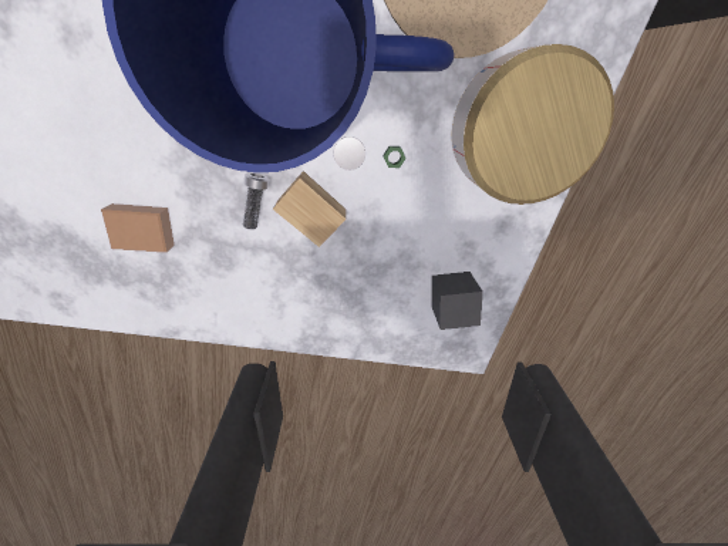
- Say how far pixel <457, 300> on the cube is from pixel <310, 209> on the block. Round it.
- 5 inches
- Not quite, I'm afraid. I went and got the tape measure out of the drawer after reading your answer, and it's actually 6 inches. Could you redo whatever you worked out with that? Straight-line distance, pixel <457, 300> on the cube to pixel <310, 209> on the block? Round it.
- 6 inches
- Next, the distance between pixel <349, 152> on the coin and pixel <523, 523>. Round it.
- 99 inches
